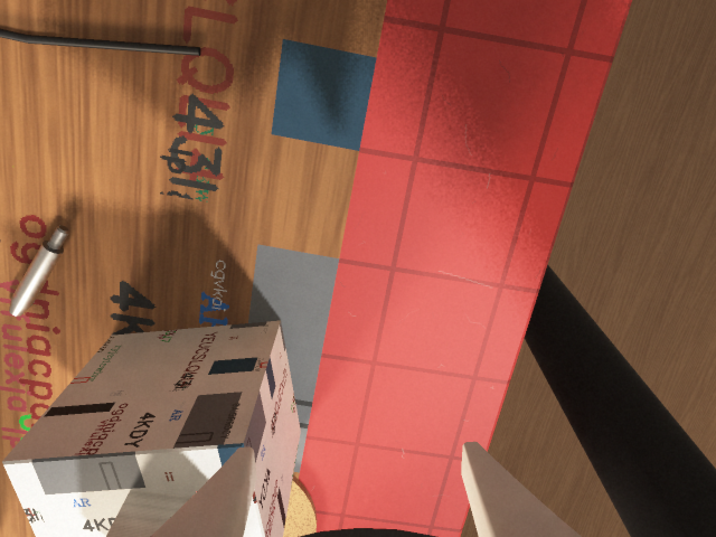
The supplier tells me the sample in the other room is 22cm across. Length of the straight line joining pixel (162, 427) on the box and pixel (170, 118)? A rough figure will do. 12cm.
